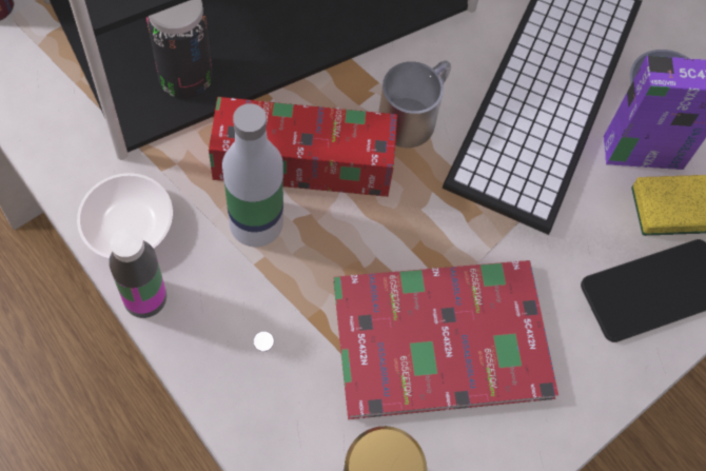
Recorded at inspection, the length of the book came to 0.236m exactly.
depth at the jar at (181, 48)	1.227m.
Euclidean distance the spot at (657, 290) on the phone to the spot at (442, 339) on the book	0.271m.
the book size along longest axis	0.236m.
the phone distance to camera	1.231m.
